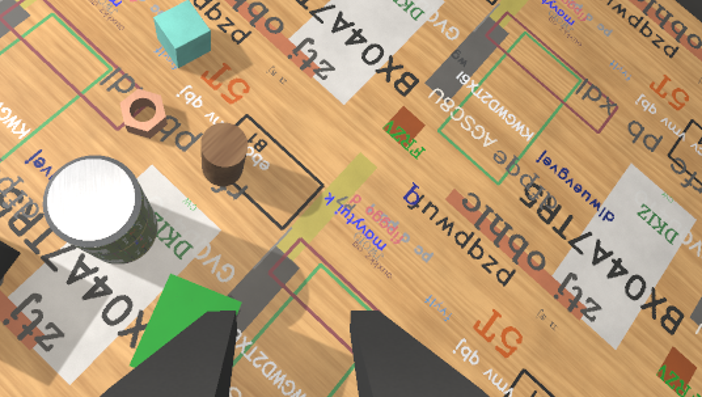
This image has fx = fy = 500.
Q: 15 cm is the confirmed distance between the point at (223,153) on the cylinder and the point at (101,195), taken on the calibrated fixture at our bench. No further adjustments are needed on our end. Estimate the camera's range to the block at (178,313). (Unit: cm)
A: 46.4 cm
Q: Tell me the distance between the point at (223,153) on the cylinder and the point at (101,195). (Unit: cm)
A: 15 cm
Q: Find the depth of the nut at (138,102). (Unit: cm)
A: 60 cm
